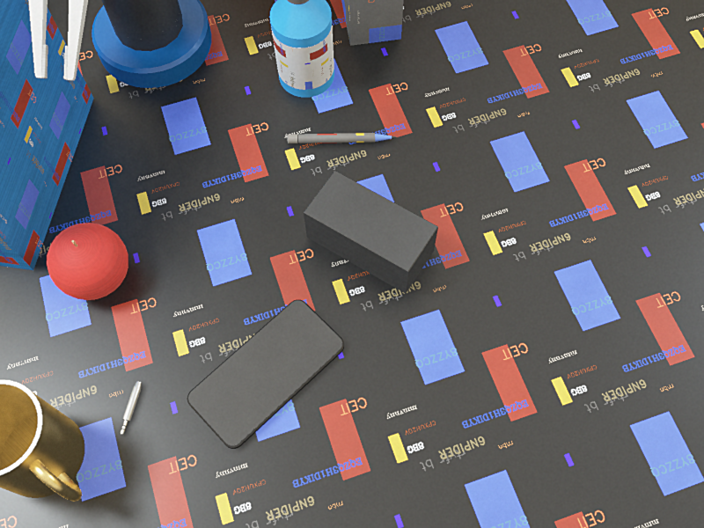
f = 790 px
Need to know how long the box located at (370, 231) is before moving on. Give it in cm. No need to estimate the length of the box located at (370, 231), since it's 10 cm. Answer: 10 cm
